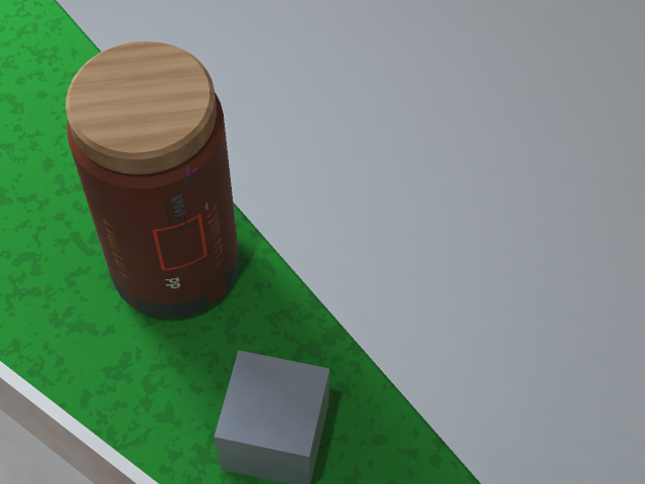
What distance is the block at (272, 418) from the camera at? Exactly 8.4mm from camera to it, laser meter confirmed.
About 526mm, going by the photo. Is 8.4mm a typo?
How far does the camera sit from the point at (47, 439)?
545mm
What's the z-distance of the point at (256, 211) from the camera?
1448mm
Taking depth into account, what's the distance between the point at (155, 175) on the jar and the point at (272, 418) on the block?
126mm
